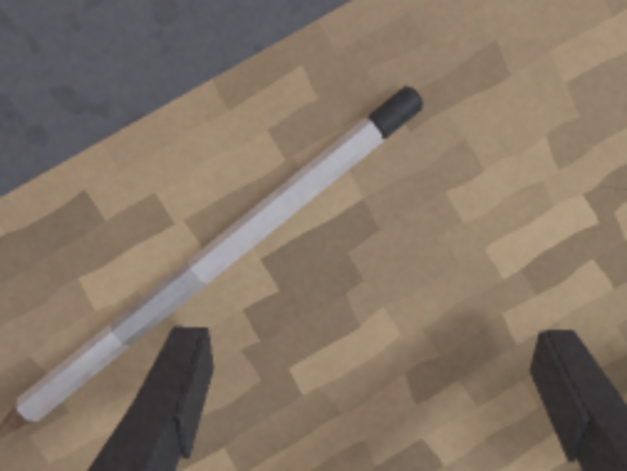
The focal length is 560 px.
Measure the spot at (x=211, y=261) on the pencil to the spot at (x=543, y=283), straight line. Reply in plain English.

Around 9 cm.

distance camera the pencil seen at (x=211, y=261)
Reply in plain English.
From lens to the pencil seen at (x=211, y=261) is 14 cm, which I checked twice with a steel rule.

14 cm, going by the figure you gave.

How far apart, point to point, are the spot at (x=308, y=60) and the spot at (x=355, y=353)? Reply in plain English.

I get 8 cm.

